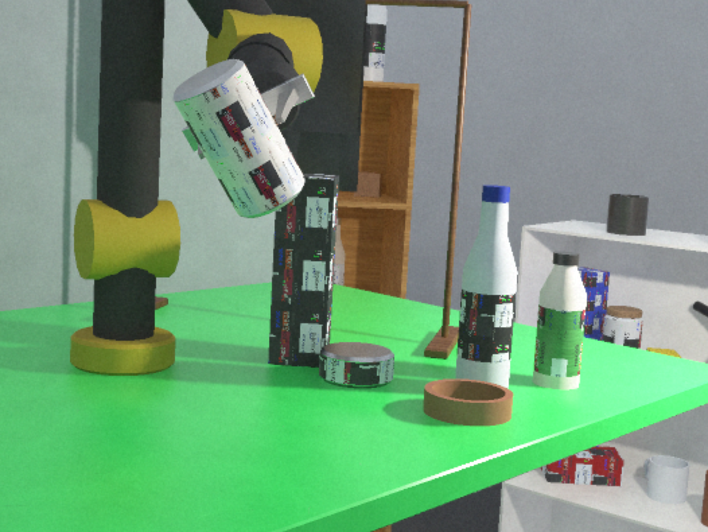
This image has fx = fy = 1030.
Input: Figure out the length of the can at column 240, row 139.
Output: 13.1 centimetres
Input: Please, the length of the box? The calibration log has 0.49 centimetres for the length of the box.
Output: 0.49 centimetres can't be right. It looks like about 22.6 centimetres.
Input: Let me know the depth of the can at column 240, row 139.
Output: 84.1 centimetres
